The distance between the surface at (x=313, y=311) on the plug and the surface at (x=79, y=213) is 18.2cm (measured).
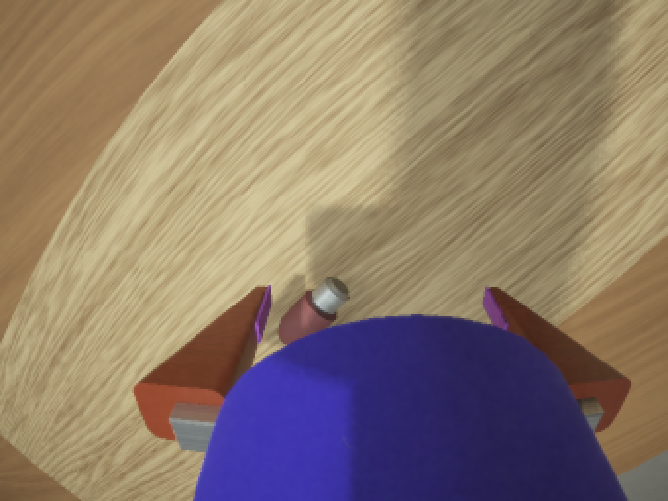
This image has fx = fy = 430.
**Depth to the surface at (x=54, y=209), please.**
about 27.2cm

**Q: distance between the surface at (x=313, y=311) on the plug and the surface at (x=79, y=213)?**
18.2cm

